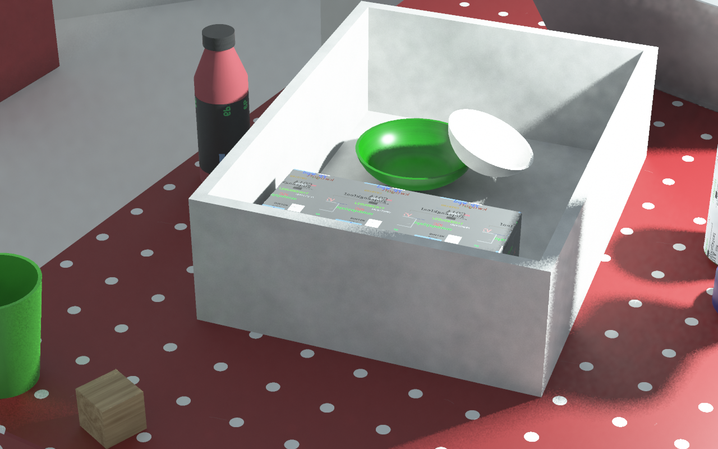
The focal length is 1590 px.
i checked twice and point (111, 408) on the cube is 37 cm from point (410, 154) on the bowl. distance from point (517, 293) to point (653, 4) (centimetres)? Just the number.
33.7
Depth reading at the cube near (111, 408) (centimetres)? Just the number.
90.9
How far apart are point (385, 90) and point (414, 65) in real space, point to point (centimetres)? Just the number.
3.4
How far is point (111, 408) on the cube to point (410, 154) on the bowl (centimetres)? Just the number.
37
